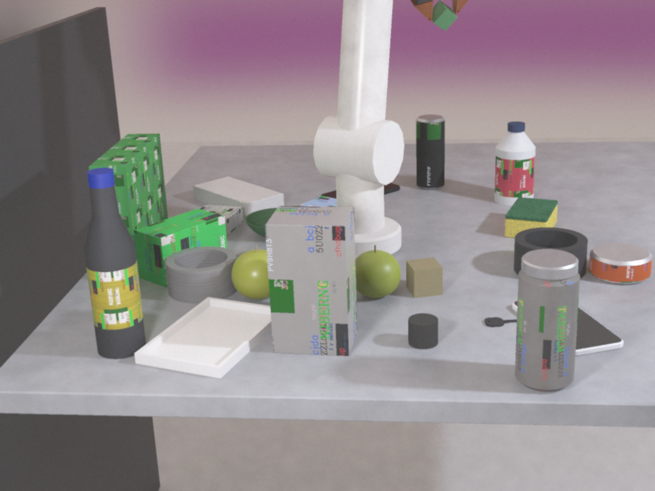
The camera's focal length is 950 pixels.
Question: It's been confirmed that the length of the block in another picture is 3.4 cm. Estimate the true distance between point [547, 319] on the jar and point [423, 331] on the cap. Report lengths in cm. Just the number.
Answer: 18.3

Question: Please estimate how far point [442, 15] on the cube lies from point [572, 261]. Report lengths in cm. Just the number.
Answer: 70.7

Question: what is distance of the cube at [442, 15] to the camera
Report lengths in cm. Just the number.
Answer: 159

